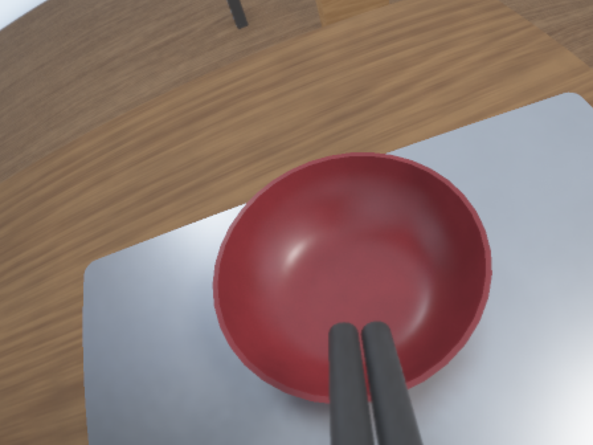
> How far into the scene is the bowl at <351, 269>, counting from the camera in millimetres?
254
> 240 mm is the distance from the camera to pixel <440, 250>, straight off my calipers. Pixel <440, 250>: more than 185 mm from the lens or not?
Yes
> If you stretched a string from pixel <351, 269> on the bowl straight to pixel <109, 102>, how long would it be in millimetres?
2045
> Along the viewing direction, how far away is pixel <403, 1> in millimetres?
428
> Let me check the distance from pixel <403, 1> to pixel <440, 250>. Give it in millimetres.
322
